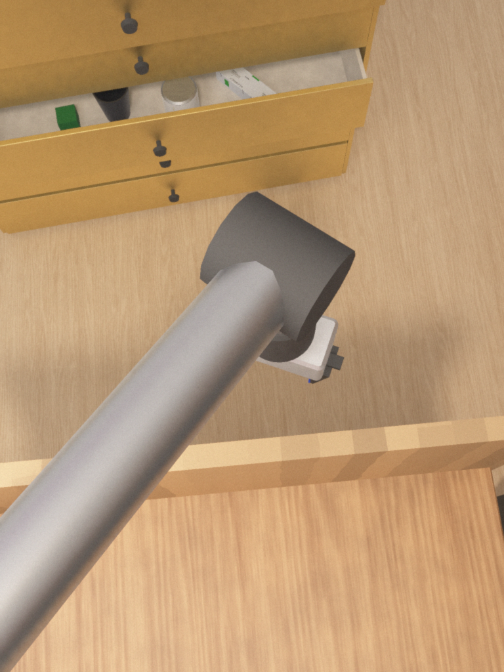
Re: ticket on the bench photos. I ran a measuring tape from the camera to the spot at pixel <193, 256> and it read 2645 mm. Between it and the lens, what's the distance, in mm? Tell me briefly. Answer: The camera is 2645 mm from the spot at pixel <193, 256>.
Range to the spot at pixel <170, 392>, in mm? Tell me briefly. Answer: That's 540 mm.
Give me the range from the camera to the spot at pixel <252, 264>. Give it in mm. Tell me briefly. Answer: It's 604 mm away.
